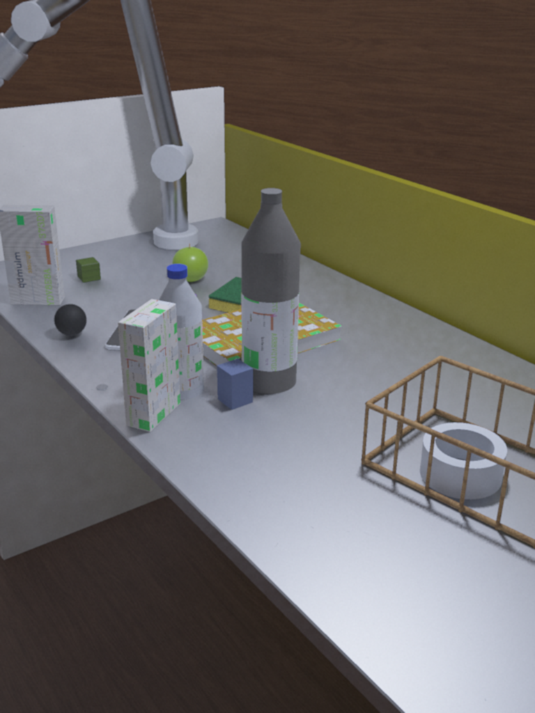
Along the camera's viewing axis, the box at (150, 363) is 113.3 cm out.
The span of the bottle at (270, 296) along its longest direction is 31.7 cm.
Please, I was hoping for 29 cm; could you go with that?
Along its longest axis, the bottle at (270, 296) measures 31.7 cm.
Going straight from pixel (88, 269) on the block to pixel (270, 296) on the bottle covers 60.1 cm.
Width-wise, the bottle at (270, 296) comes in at 8.4 cm.
